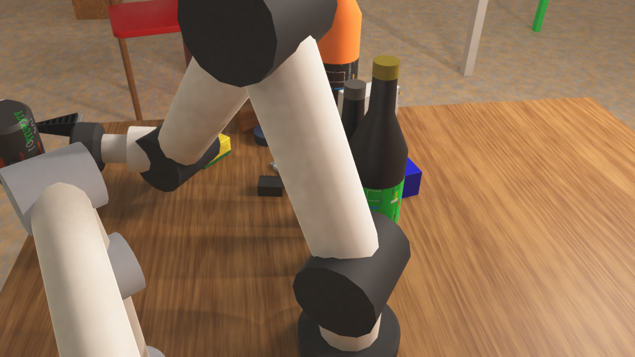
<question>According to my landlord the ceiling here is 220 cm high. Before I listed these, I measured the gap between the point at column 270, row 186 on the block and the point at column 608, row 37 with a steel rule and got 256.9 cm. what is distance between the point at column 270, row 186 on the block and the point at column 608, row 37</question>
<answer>256.9 cm</answer>
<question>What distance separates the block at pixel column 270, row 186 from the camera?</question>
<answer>59.9 cm</answer>
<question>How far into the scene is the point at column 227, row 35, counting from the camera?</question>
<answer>27.6 cm</answer>
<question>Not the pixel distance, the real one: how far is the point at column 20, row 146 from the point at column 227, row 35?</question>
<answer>34.7 cm</answer>
